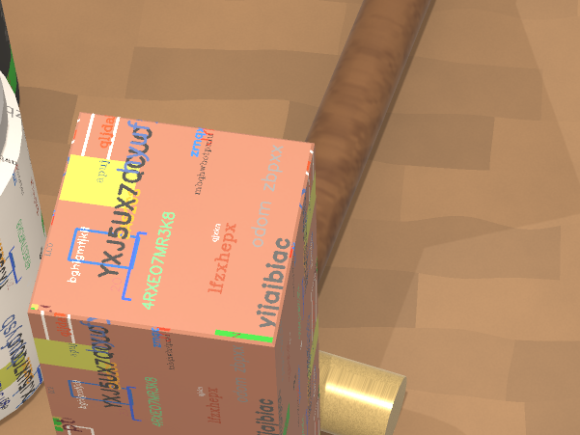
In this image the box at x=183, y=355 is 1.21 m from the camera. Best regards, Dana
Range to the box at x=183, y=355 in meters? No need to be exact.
1.21
